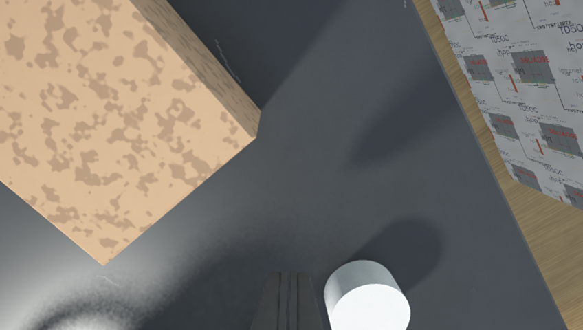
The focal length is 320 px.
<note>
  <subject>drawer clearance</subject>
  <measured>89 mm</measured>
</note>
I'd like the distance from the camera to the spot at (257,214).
144 mm
